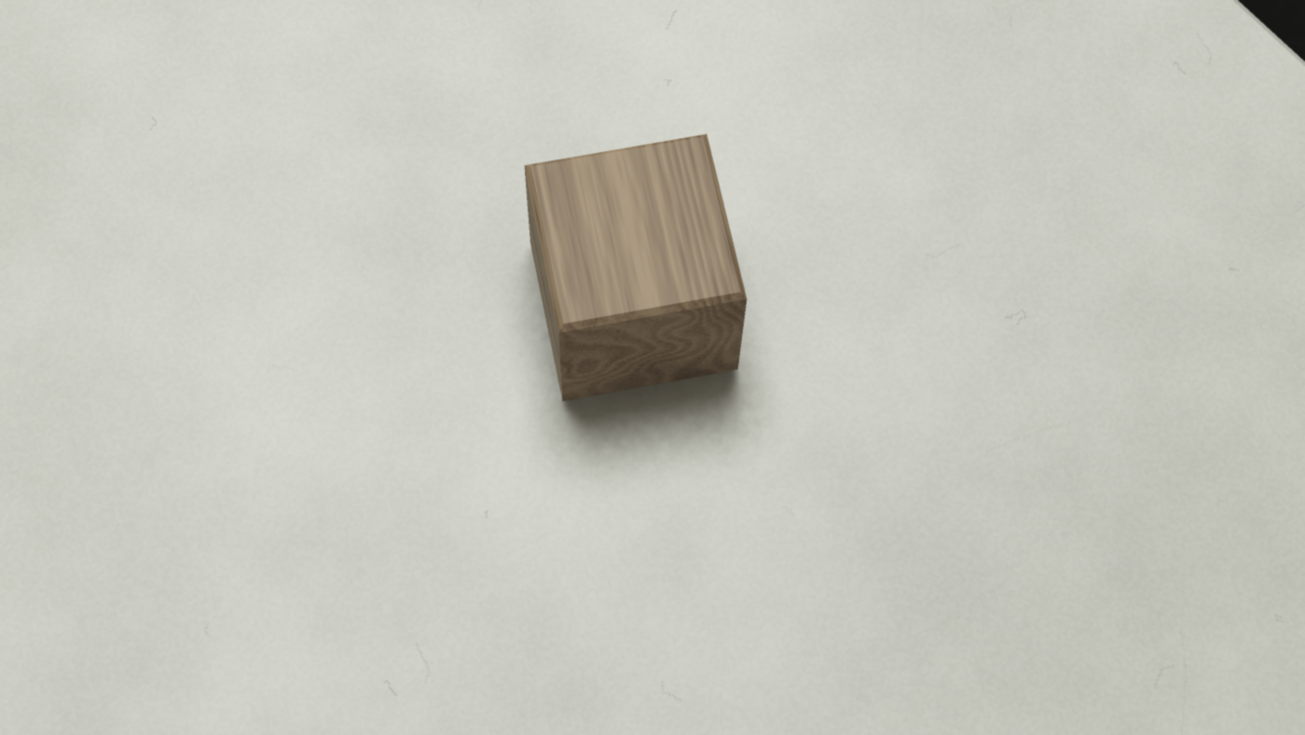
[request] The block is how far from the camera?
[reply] About 34.7 cm.
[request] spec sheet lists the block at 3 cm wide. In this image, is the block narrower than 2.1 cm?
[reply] No.
